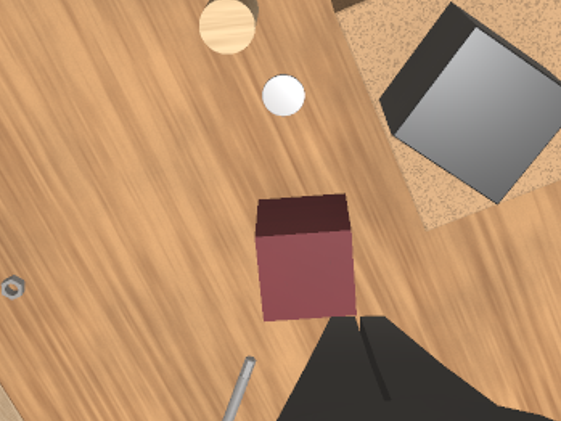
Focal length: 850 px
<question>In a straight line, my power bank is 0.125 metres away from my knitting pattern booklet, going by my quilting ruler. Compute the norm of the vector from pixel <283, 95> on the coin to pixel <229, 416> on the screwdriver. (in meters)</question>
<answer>Approximately 0.166 metres</answer>
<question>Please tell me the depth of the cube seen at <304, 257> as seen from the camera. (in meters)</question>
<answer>Approximately 0.36 metres</answer>
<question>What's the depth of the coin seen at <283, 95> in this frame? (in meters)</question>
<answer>Approximately 0.371 metres</answer>
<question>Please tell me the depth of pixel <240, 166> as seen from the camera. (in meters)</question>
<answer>Approximately 0.387 metres</answer>
